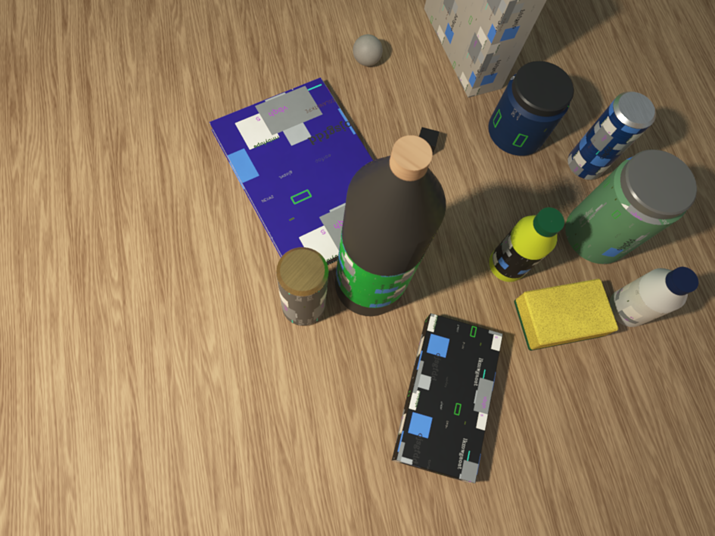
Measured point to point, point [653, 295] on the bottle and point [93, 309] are 66 centimeters apart.
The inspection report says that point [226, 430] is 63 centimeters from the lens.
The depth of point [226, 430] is 63 centimeters.
